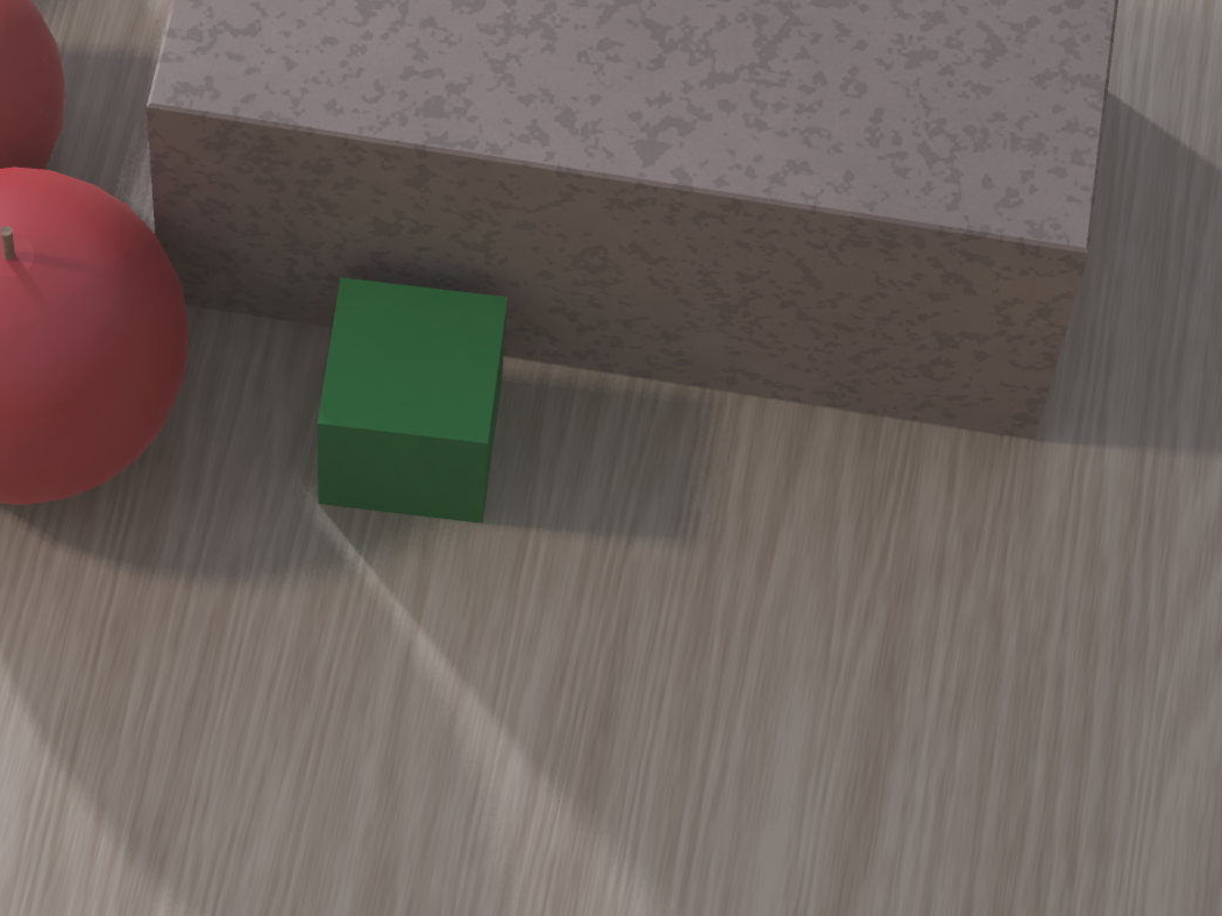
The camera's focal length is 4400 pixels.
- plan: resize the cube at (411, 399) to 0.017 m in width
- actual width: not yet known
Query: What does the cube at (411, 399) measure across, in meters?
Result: 0.039 m
